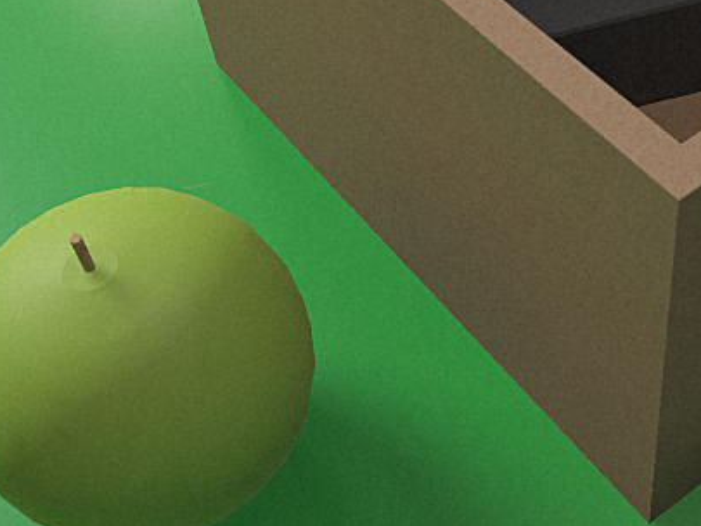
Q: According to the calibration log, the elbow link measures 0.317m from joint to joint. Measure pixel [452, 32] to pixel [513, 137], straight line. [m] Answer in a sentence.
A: I'd say 0.023m.
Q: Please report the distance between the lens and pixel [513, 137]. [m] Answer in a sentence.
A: I'd estimate 0.253m.
